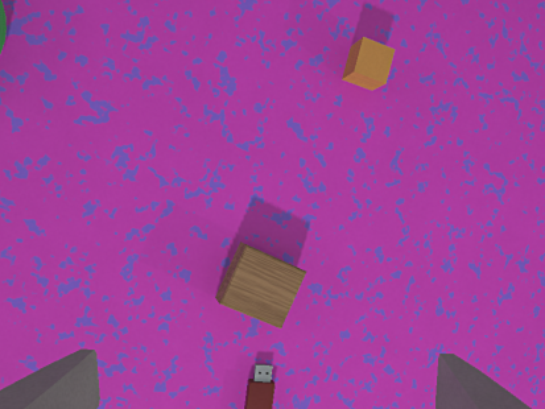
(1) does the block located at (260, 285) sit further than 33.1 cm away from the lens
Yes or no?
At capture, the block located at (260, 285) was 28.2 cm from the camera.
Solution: No
